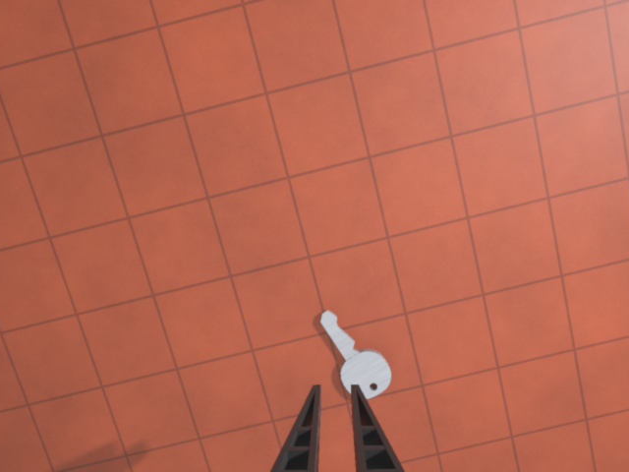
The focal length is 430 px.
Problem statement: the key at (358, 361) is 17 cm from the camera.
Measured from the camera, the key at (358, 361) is 17 cm away.
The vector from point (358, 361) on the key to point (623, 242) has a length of 11.3 cm.
